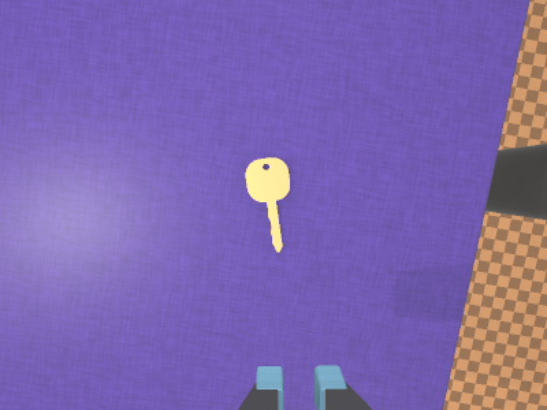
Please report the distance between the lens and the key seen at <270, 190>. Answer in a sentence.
It's 22.9 centimetres away.
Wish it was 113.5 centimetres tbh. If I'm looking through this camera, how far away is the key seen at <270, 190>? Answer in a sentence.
Its depth is about 22.9 centimetres.
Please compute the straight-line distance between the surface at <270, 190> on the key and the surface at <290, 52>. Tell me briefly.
~8.4 centimetres
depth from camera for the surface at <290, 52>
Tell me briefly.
22.7 centimetres.
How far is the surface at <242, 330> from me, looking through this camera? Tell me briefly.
Maybe 23.8 centimetres.
